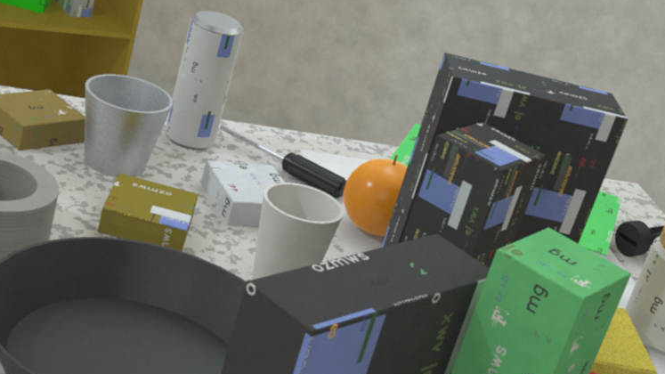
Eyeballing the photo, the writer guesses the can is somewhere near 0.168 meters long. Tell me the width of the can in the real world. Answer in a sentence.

Edge to edge, the can spans 0.052 meters.

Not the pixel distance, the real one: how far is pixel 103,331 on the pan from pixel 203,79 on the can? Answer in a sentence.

Going straight from pixel 103,331 on the pan to pixel 203,79 on the can covers 0.39 meters.

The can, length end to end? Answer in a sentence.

The overall length of the can works out to 0.14 meters.

